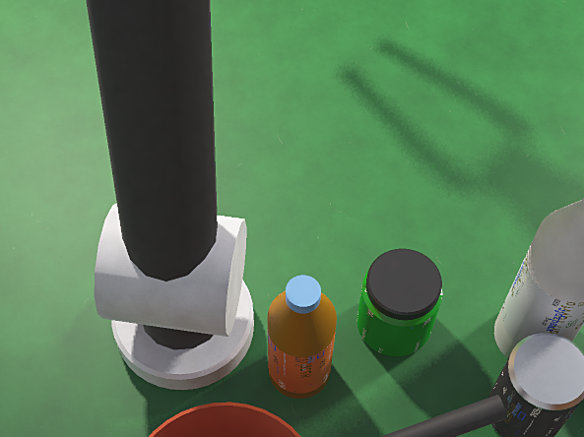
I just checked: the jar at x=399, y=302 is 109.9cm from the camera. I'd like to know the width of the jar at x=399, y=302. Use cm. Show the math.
Distance from the camera = 109.9 cm, as given
Opposite edges: (360, 296), (438, 309)
Span in the image = sqrt((438 - 360)^2 + (309 - 296)^2) = 79 px
Focal length: about 980 px
Physical span = distance from the camera * span in the image / focal length = 109.9 * 79 / 980 = 8.9 cm
